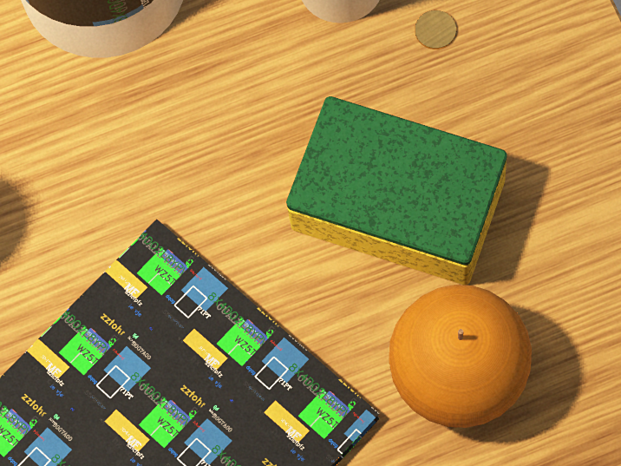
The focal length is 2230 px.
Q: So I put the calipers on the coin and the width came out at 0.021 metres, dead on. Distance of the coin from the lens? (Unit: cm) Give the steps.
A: Real size = 2.1 cm, as given
Opposite edges: (415, 29), (455, 29)
Apparent size = 455 - 415 = 40 px
Depth = focal length * real size / apparent size = 2230 * 2.1 / 40 = 117.1 cm
